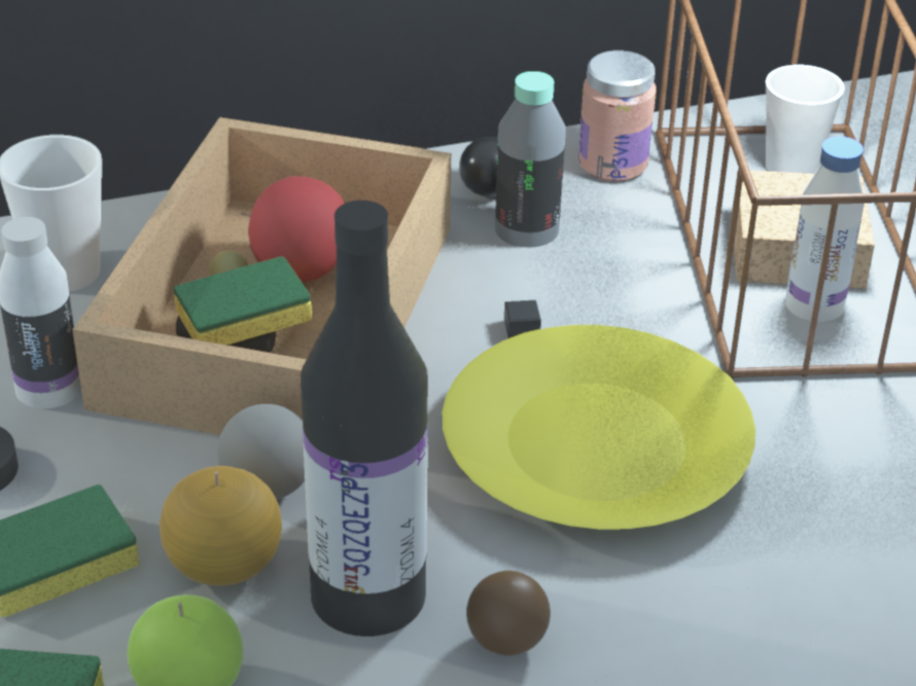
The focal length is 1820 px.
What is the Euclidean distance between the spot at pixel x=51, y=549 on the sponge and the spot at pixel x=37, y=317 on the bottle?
~18.6 cm.
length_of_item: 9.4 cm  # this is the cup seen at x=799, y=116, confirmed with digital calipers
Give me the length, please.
9.4 cm.
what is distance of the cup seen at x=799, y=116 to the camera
~154.3 cm.
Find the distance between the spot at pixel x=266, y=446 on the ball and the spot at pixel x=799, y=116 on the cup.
~59.2 cm.
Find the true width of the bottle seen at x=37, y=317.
~4.7 cm.
